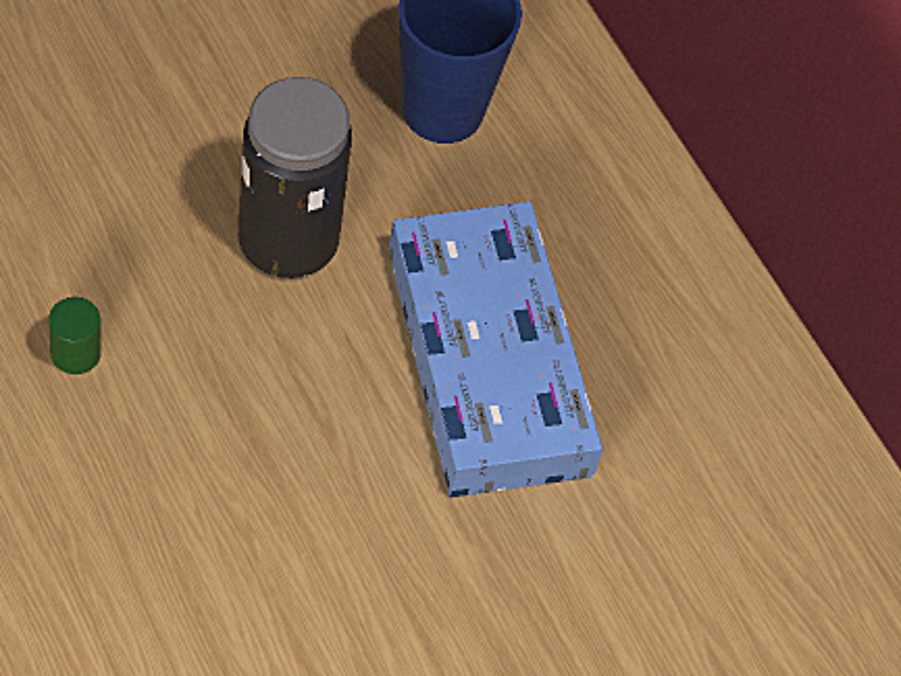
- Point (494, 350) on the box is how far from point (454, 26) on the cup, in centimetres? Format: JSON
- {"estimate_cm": 23}
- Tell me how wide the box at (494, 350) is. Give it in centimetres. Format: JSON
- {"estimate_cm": 9}
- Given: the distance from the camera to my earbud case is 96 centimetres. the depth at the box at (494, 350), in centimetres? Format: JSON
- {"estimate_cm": 154}
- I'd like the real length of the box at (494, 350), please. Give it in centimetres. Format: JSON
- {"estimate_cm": 18}
